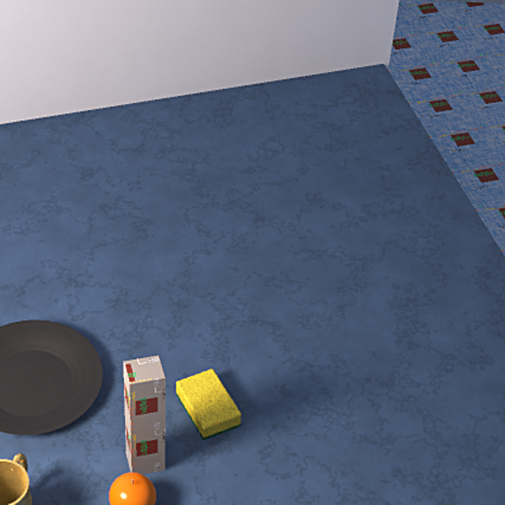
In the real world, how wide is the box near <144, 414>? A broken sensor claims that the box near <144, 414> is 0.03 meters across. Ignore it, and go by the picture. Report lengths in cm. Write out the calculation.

Depth ≈ 167.6 cm
Edges: (126, 415), (165, 414)
Size in the image = √((165 - 126)² + (415 - 414)²) = 39 px
Focal length ≈ 1240 px
Physical size = depth × size in the image / focal length = 167.6 × 39 / 1240 = 5.3 cm
